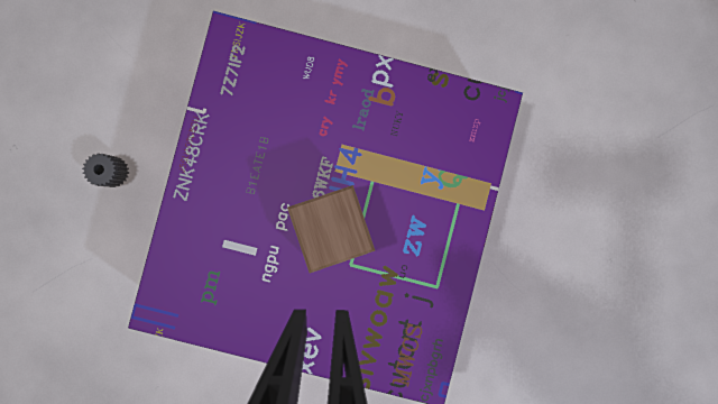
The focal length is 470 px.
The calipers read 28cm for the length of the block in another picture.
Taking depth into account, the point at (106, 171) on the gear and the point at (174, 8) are 11.7cm apart.
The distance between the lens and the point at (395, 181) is 25.7cm.
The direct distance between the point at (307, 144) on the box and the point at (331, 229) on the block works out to 5.7cm.
